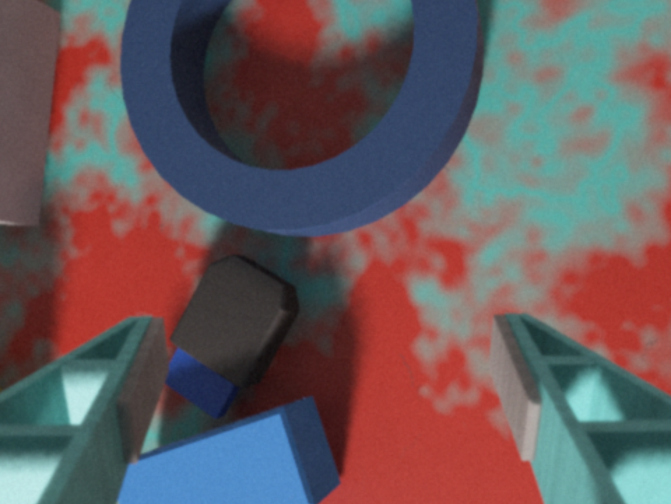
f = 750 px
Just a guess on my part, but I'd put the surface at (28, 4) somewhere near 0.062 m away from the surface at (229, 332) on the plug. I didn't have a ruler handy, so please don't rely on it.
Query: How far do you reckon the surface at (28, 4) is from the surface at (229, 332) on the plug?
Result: 0.133 m
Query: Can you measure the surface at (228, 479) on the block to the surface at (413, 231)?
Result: 0.09 m
